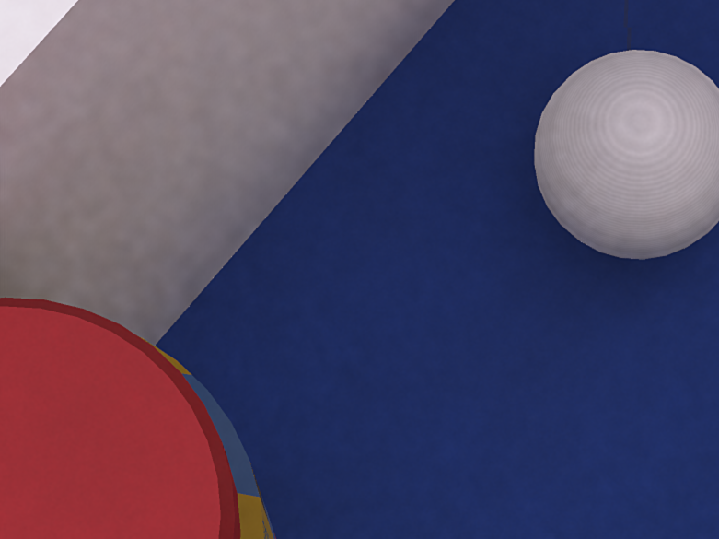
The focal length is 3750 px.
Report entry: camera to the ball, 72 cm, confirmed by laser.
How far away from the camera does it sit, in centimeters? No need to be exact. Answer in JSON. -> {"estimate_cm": 72}
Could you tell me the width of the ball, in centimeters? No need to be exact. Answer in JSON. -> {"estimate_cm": 4}
